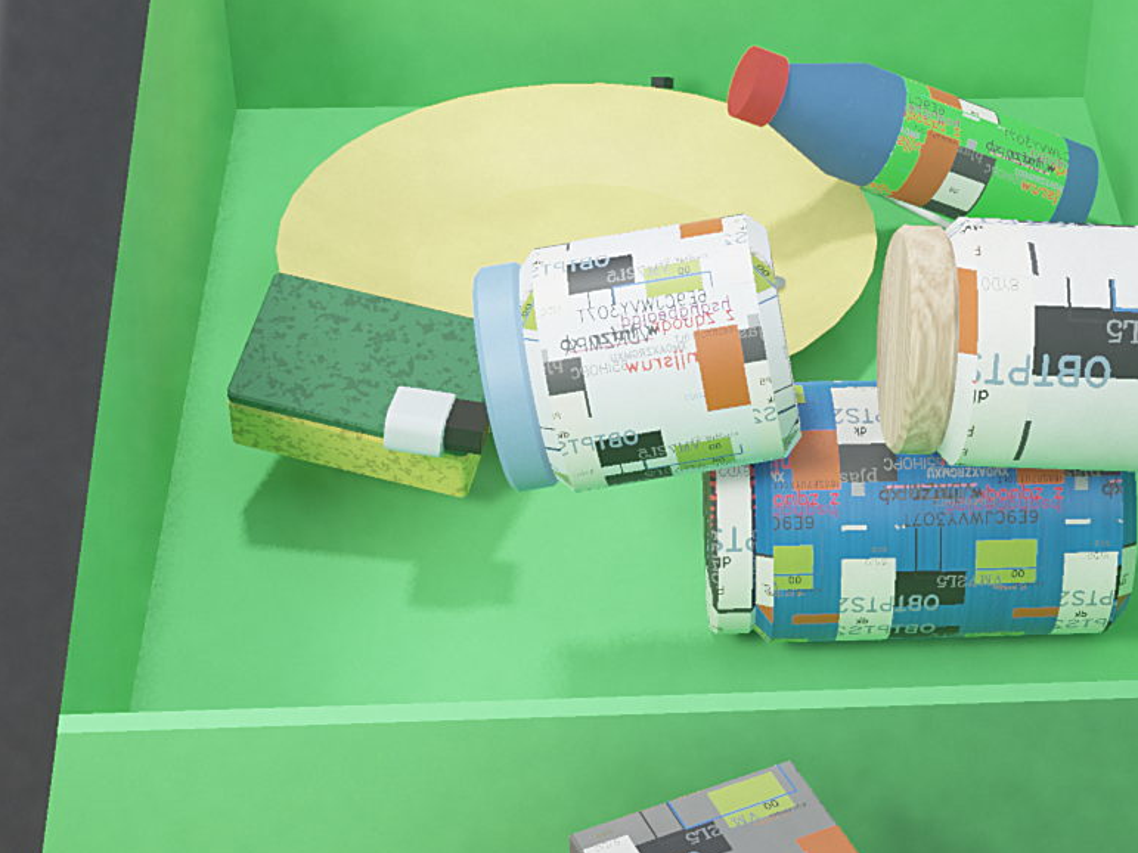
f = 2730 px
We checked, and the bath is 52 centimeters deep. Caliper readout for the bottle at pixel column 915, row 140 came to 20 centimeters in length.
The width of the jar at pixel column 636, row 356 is 12 centimeters.
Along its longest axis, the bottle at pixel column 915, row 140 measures 20 centimeters.
